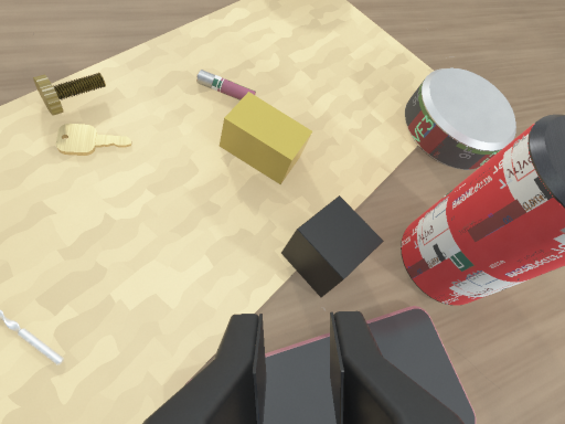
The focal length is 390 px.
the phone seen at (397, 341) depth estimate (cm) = 23.4
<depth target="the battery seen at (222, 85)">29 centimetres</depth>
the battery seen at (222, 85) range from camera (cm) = 29
